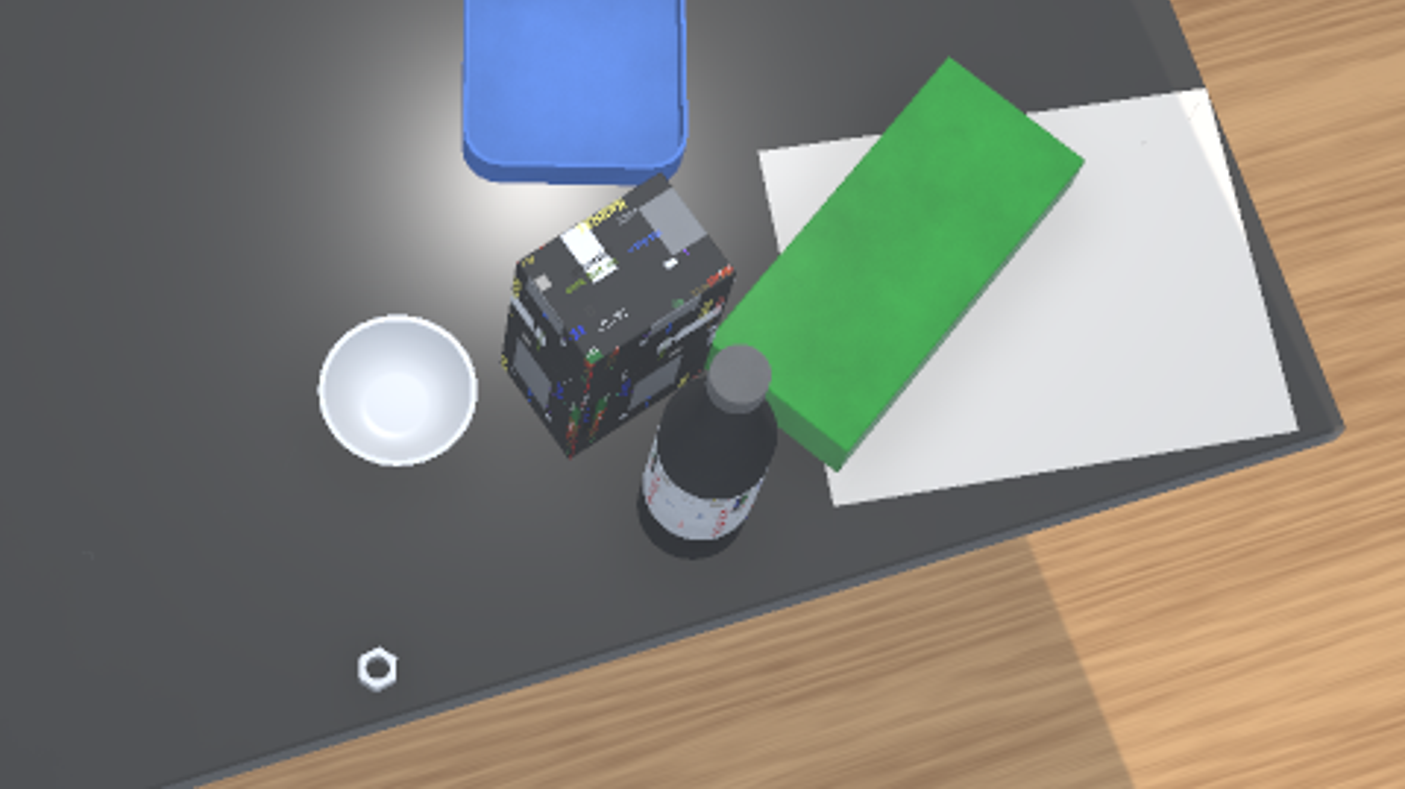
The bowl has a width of 0.08 meters.
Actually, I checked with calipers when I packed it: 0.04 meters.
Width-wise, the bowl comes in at 0.04 meters.
